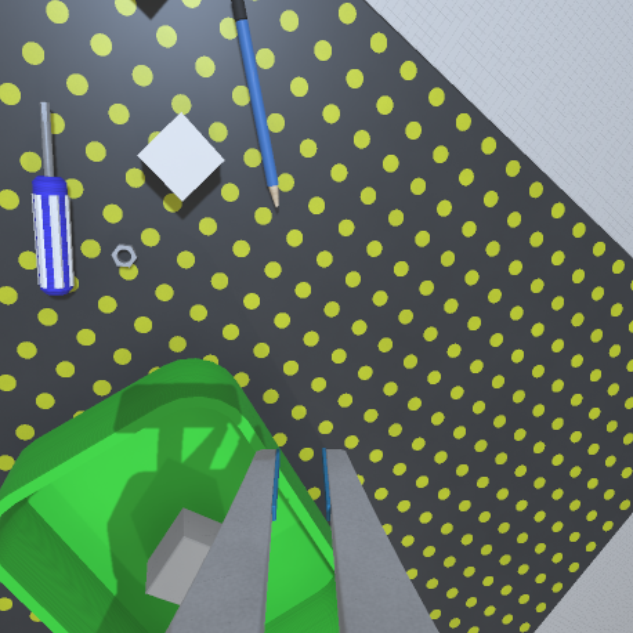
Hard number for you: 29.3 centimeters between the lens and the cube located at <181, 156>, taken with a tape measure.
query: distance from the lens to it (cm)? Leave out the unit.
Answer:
29.3
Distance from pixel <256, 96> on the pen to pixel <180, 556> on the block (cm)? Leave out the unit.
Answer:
31.2
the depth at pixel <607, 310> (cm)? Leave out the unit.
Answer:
44.2
